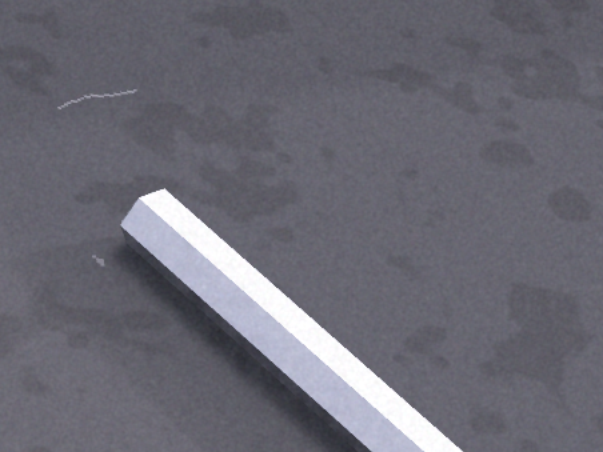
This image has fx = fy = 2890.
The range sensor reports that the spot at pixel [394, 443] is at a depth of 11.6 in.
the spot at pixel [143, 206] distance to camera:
12.4 in
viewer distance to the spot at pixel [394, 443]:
11.6 in
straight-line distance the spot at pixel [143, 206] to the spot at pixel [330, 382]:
1.2 in
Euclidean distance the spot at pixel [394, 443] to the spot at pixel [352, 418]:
0.2 in
